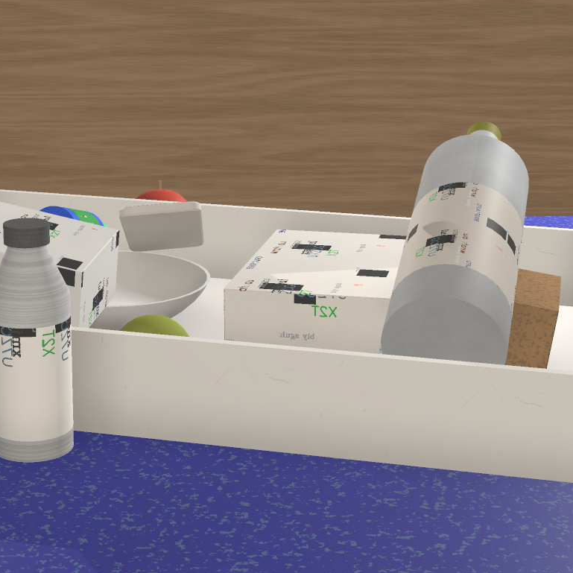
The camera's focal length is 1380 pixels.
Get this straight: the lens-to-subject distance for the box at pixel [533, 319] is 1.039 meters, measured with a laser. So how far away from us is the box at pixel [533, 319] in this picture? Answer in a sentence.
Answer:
The camera is 1.039 meters from the box at pixel [533, 319].
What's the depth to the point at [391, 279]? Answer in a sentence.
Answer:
It's 1.134 meters away.
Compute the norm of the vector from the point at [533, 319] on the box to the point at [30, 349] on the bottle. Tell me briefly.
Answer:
0.38 meters
